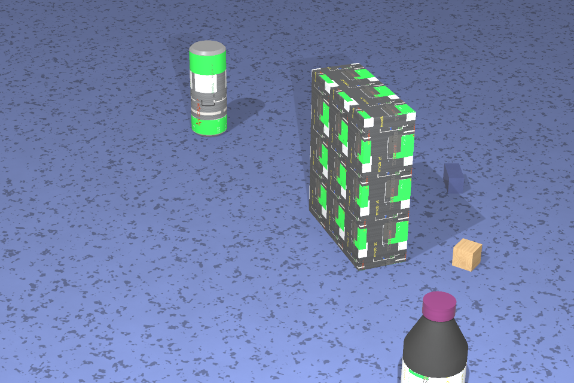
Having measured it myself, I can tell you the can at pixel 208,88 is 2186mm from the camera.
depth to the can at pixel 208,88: 2186mm
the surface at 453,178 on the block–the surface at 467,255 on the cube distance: 256mm
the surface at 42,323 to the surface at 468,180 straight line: 830mm
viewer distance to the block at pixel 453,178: 2028mm
